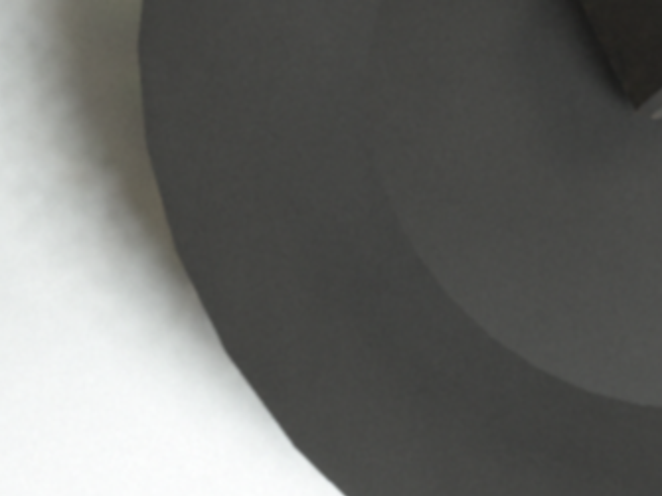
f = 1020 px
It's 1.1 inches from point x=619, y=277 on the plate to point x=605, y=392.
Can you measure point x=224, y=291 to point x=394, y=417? 1.7 inches
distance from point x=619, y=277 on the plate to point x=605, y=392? 1.1 inches
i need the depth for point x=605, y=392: 9.2 inches
